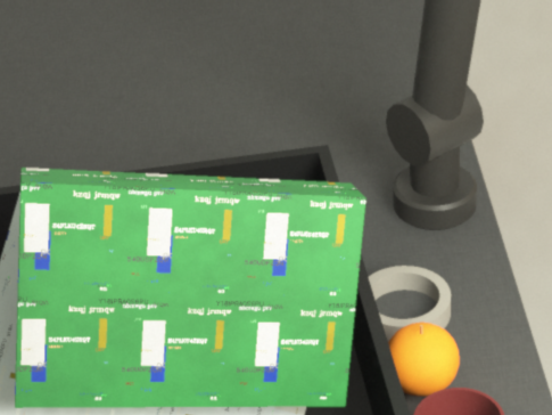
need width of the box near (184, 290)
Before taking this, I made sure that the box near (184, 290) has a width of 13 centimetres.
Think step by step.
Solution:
Physical size ≈ 13.0 cm (your figure)
No estimate is needed, so the answer is 13.0 cm.
